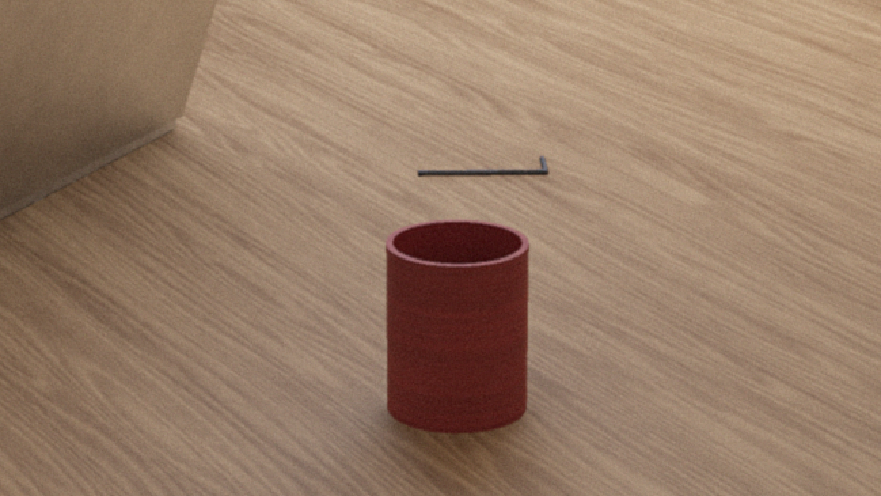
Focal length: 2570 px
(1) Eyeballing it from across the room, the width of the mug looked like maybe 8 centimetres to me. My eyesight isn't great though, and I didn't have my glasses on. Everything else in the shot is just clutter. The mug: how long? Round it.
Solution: ~10 centimetres
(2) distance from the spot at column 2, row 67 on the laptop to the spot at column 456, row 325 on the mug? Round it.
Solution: ~34 centimetres
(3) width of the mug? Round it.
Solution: ~6 centimetres
